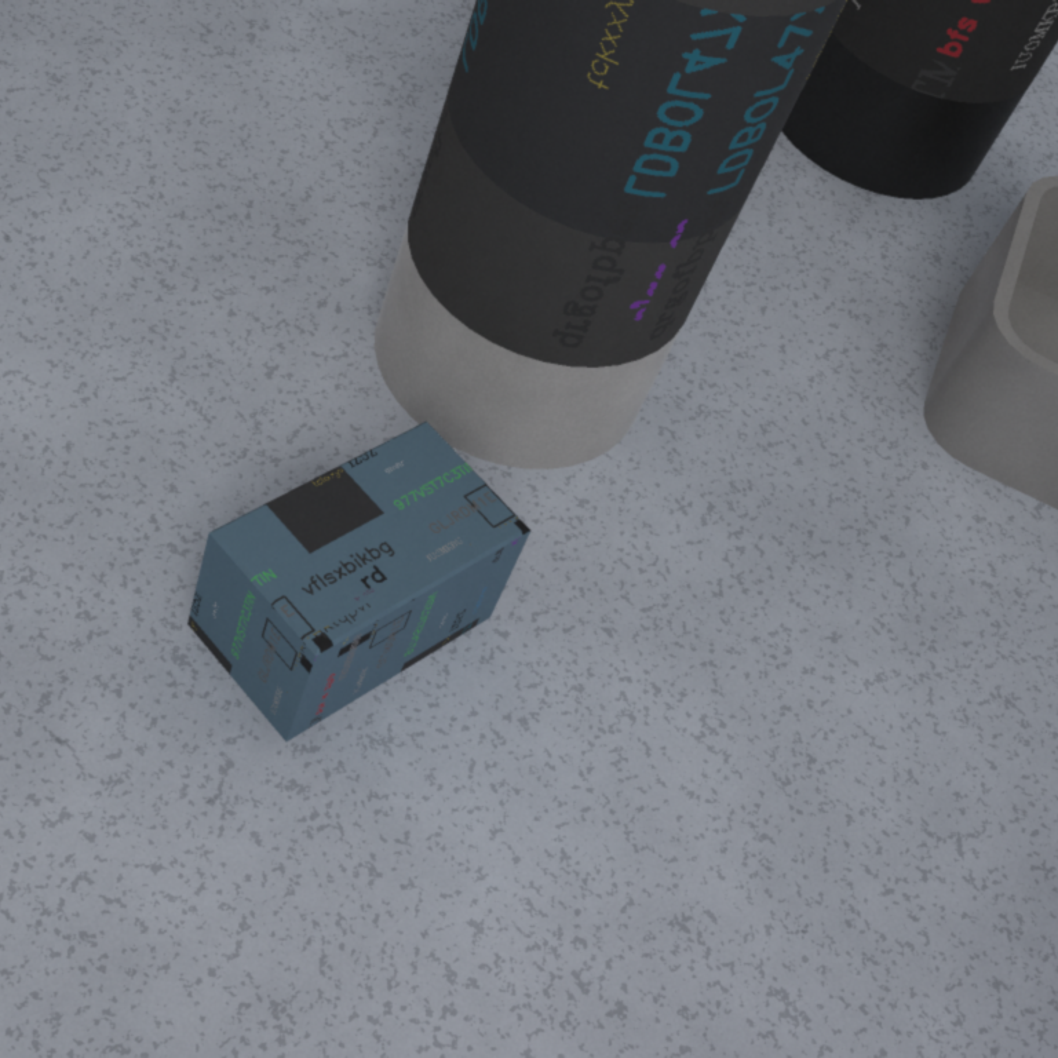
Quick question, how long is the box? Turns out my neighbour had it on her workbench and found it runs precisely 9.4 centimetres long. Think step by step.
True span = 9.4 cm (as stated)
No estimate is needed, so the answer is 9.4 cm.
